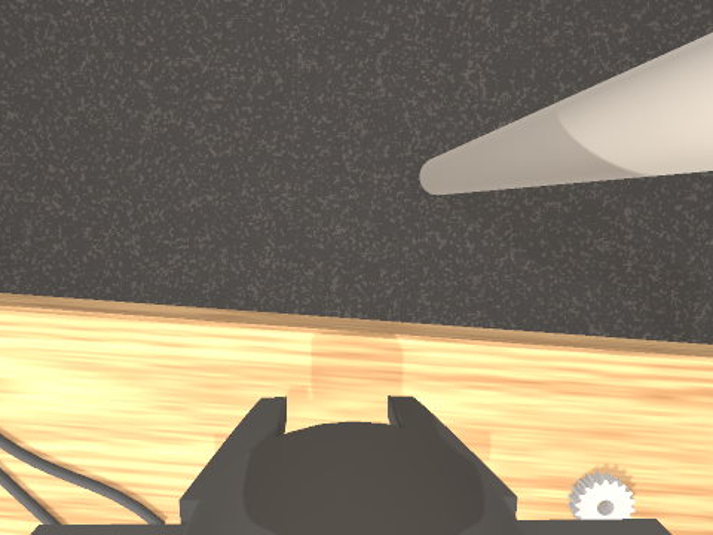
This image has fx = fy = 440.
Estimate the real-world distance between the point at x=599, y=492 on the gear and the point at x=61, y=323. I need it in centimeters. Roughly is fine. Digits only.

29

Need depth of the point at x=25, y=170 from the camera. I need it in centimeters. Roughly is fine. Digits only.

103

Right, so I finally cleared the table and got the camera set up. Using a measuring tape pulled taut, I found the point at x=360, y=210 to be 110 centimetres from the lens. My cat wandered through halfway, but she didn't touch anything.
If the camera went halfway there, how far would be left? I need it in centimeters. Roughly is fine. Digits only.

55

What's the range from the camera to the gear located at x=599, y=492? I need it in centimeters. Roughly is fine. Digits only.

24

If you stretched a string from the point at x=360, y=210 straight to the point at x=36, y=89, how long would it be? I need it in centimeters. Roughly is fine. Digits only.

83

